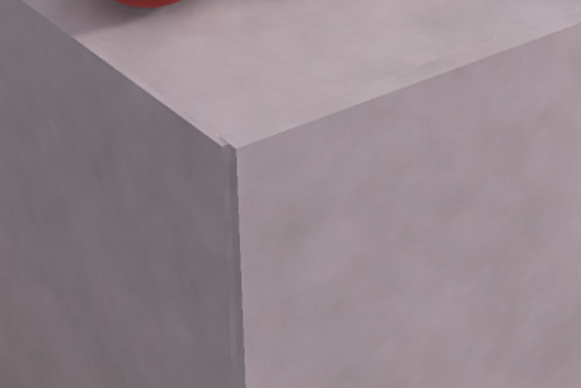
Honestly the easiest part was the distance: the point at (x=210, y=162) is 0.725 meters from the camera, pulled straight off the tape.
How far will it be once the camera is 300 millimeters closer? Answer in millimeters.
425 millimeters.
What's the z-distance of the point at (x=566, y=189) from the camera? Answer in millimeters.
837 millimeters.
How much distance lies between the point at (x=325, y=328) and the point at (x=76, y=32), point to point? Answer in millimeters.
163 millimeters.
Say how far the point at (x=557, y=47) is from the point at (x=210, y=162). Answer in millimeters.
166 millimeters.
